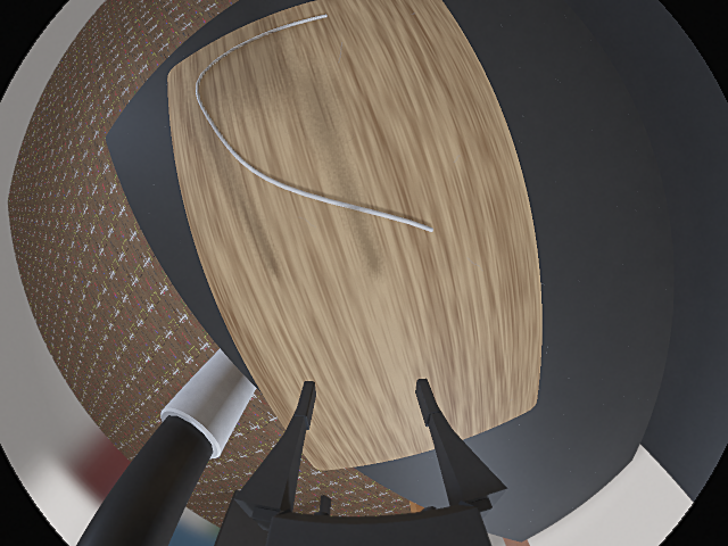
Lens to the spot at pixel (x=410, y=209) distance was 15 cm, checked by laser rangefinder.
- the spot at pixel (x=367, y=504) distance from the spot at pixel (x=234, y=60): 235.5 cm
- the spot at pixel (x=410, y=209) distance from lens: 15 cm
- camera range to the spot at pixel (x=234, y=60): 12.2 cm
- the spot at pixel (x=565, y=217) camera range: 15.1 cm
